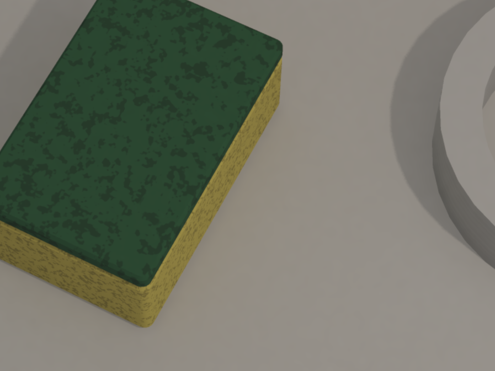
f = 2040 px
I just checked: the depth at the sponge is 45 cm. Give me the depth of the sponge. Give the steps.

Depth ≈ 45.0 cm, as given
There's nothing to calculate: the depth is 45.0 cm.
